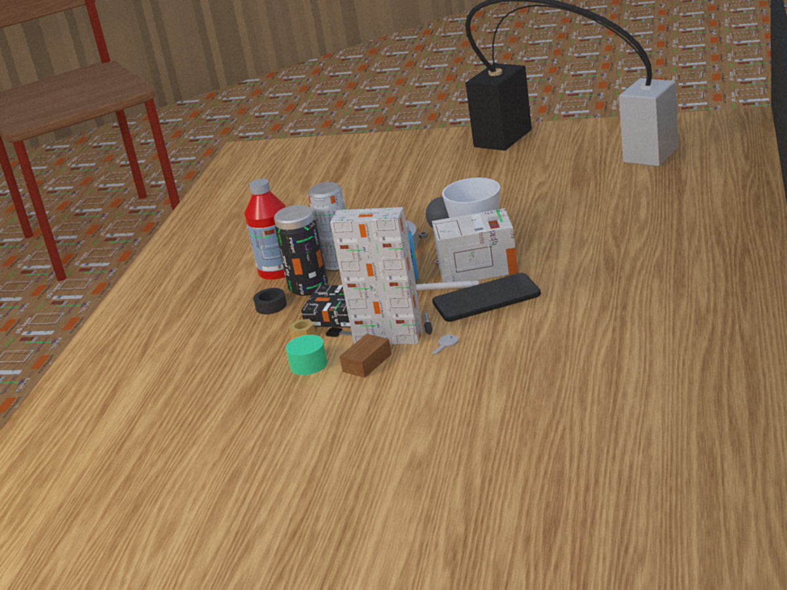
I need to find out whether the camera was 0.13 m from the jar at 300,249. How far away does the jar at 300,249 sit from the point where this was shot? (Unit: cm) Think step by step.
Real span ≈ 13.7 cm
Opposite edges: (291, 206), (310, 294)
Span in the image = √((310 - 291)² + (294 - 206)²) = 90 px
Focal length ≈ 1240 px
Distance from the camera = focal length · real span / span in the image = 1240 · 13.7 / 90 = 188.8 cm
